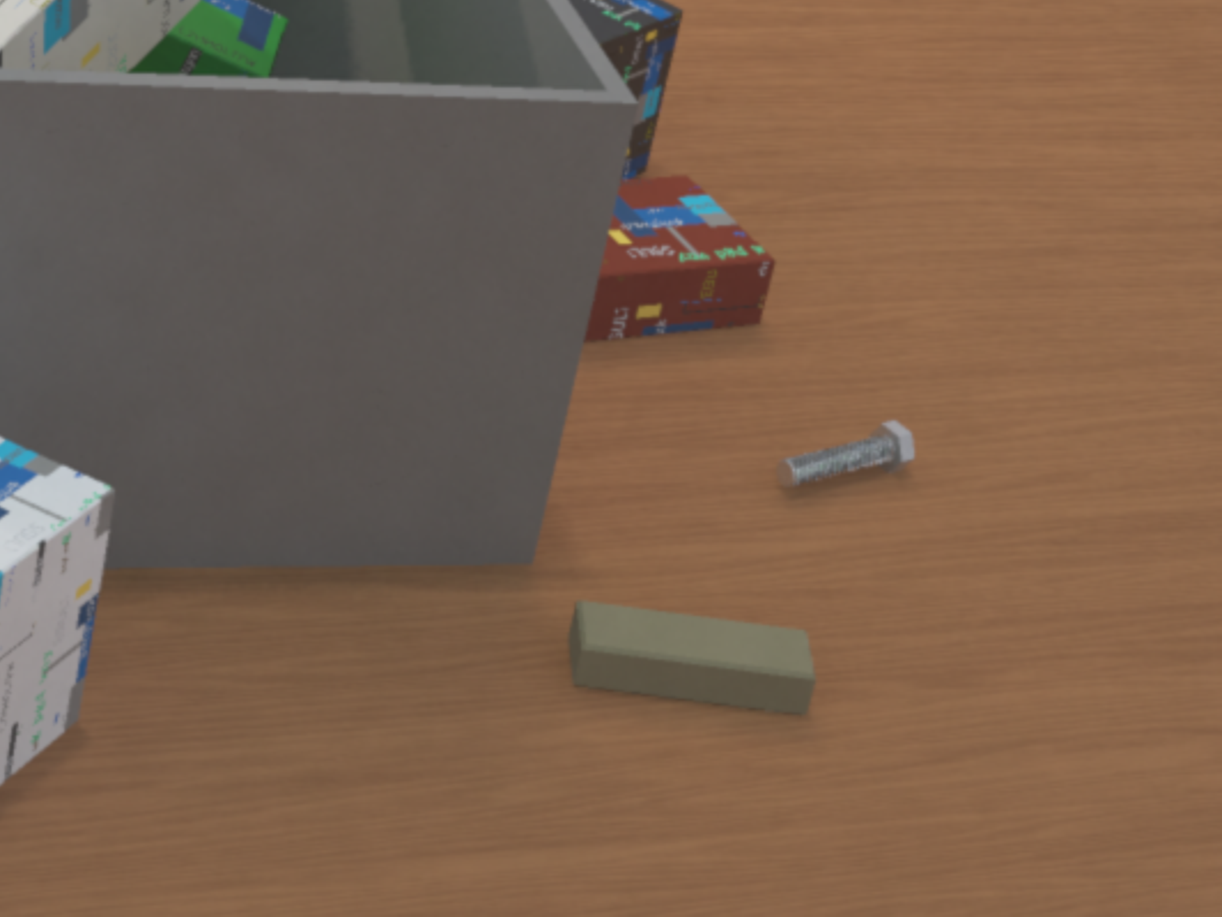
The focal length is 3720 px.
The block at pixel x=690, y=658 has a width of 28 mm.
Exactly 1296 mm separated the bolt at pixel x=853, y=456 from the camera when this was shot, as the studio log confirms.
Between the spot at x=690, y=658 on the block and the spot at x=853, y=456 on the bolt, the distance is 164 mm.
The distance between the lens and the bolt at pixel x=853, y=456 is 1296 mm.
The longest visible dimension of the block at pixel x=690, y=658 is 77 mm.
